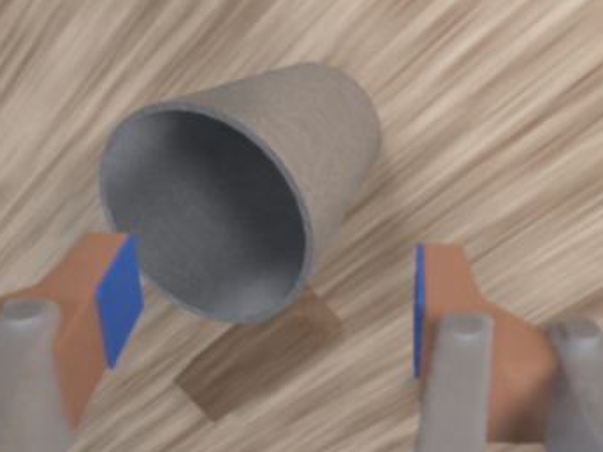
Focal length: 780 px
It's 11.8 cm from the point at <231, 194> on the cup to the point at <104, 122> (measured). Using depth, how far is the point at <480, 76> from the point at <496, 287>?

Around 11.3 cm

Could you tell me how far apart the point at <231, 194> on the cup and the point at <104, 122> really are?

11.8 cm

